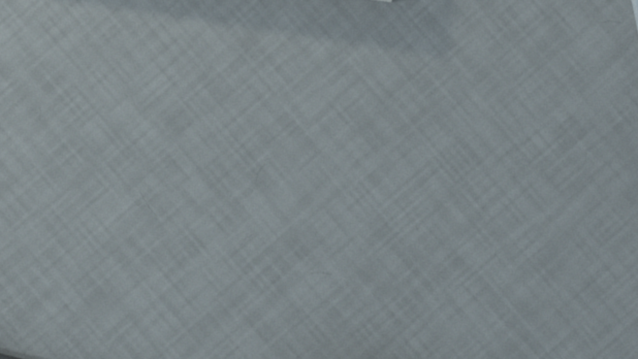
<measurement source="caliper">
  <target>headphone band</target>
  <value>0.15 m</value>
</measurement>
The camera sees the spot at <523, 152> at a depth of 2.23 m.
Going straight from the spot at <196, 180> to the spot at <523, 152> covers 0.2 m.
